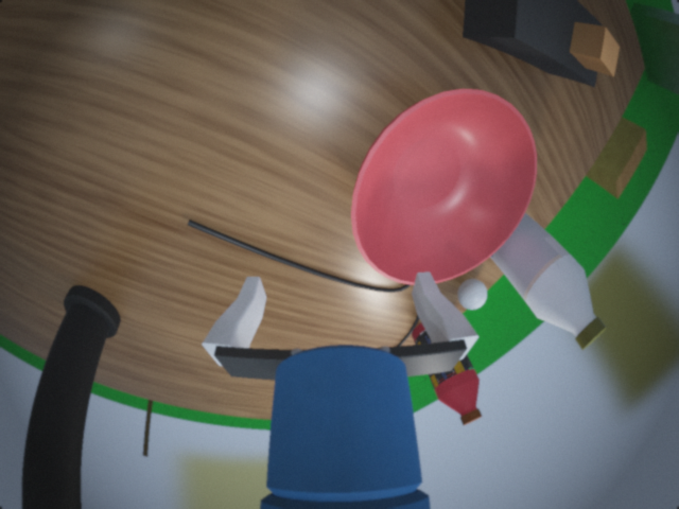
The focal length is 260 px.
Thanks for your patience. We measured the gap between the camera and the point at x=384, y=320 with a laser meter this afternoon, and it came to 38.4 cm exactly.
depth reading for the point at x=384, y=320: 38.4 cm
